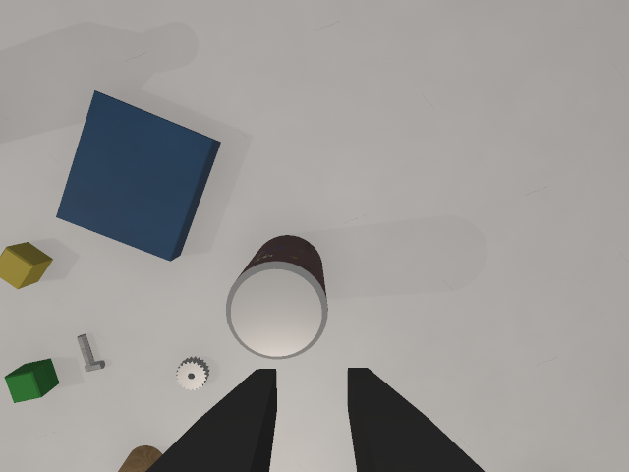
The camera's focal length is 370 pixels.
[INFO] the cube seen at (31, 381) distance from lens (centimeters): 34.3
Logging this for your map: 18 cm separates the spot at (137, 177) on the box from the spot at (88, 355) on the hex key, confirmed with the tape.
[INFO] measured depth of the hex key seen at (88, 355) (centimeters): 35.2
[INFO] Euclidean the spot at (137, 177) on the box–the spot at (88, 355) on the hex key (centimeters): 18
